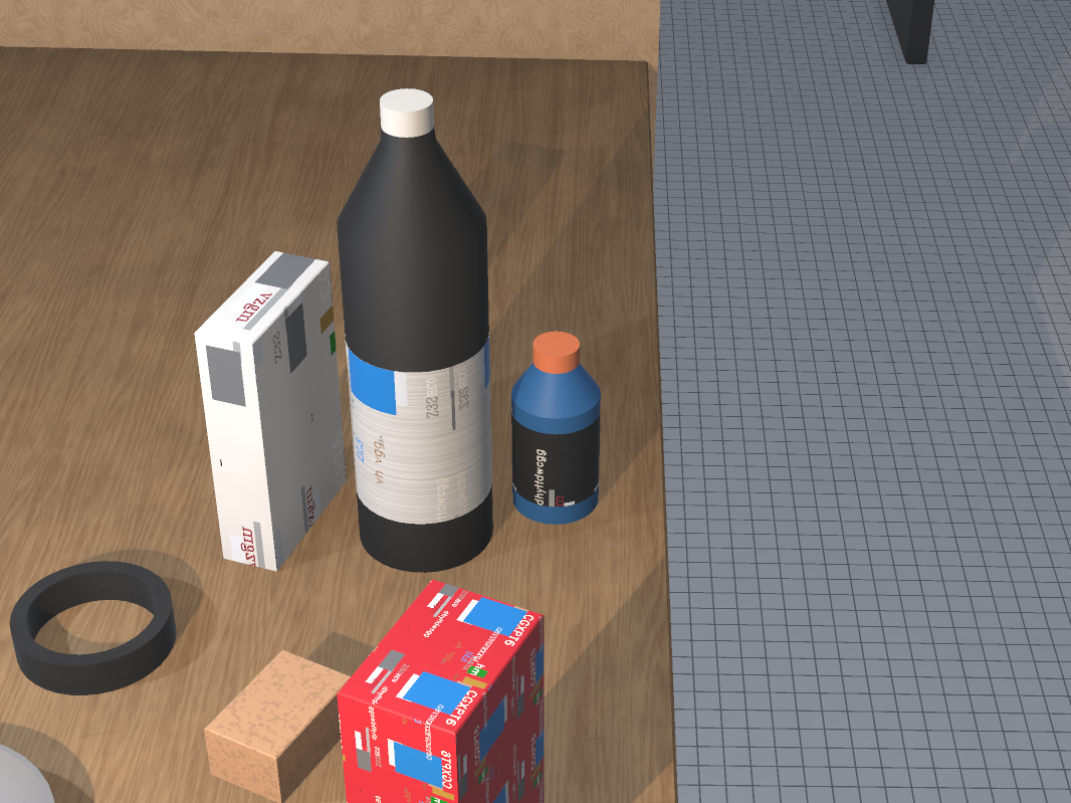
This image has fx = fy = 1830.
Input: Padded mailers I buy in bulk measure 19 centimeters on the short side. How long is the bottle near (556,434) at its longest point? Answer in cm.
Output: 13 centimeters
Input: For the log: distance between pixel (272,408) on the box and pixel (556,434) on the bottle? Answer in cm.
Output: 18 centimeters
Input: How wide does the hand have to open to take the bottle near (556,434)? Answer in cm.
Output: 6 centimeters
